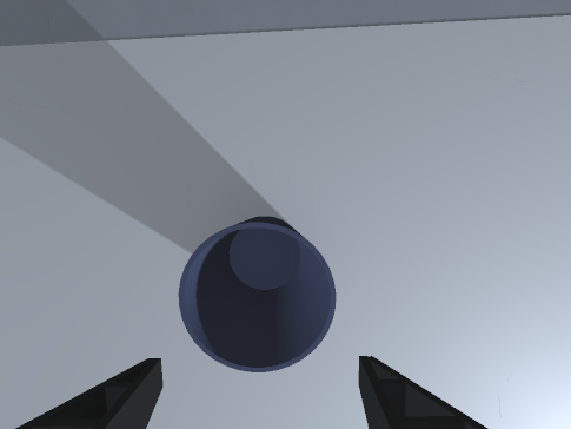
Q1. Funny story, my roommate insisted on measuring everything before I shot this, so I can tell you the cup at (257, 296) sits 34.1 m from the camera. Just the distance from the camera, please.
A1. That 34.1 m doesn't fit this picture. I'd estimate 34.1cm.

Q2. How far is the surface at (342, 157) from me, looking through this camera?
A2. The surface at (342, 157) sits about 34.2cm away.

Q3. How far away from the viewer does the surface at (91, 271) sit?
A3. It's roughly 35.5cm from the lens.

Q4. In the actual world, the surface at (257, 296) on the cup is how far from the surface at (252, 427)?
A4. roughly 12.4cm

